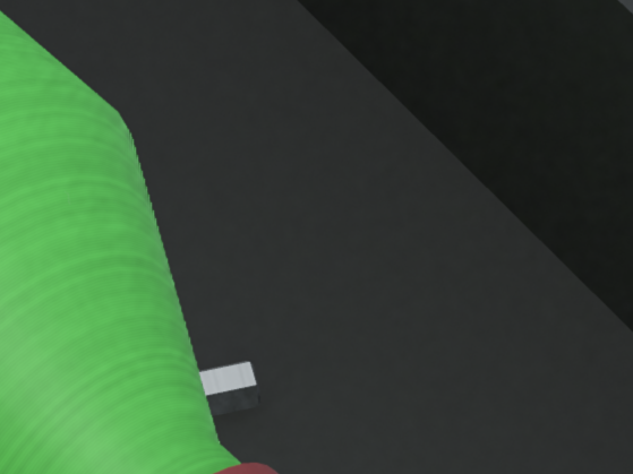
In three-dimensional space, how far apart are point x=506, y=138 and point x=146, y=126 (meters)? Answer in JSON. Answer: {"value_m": 0.06}
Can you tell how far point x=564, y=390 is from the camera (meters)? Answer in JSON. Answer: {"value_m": 0.51}
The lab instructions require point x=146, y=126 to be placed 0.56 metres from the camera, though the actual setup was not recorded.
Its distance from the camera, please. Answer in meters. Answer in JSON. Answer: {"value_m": 0.53}
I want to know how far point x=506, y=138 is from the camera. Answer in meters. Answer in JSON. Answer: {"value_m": 0.51}
